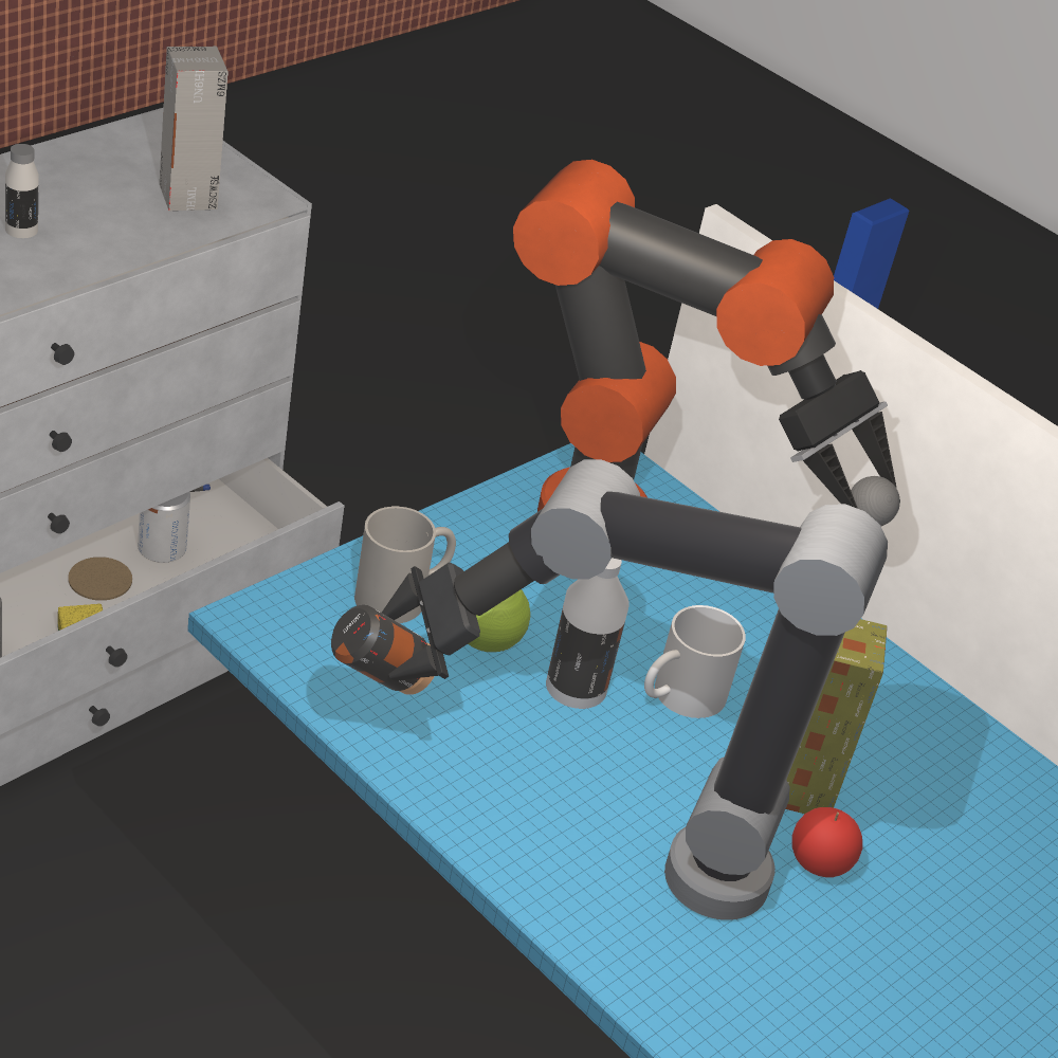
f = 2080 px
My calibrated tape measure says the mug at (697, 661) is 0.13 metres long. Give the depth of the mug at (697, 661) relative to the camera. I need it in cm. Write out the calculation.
True span ≈ 13.0 cm (from the question)
Opposite edges: (675, 712), (723, 611)
Span in pixels = sqrt((723 - 675)^2 + (712 - 611)^2) = 112 px
Depth = focal length * true span / span in pixels = 2080 * 13.0 / 112 = 241.4 cm
